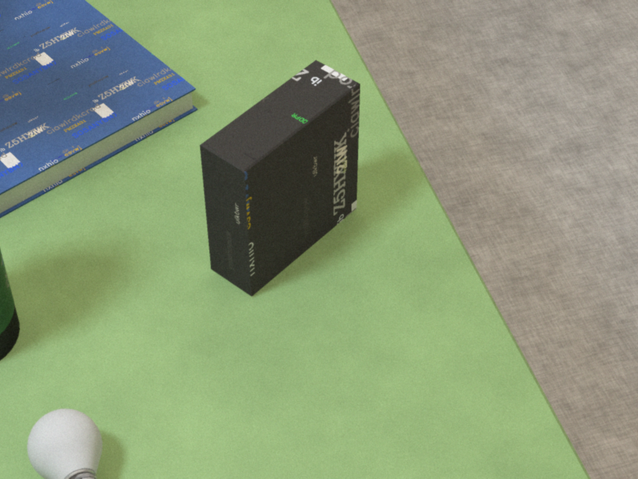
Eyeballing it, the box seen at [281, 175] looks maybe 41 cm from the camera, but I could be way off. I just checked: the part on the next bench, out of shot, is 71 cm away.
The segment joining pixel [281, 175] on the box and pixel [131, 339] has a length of 10 cm.
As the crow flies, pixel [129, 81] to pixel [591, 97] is 124 cm.
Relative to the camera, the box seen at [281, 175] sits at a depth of 56 cm.
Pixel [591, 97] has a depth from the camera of 182 cm.
